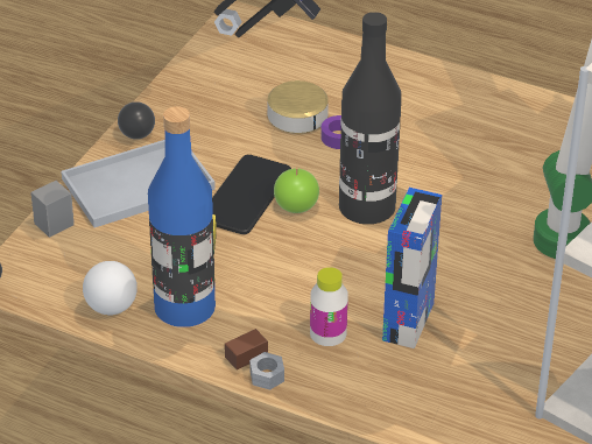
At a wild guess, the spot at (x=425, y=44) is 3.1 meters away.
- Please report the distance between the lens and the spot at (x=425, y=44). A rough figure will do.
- ~3.9 meters
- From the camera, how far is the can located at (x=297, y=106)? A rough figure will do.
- ~2.6 meters
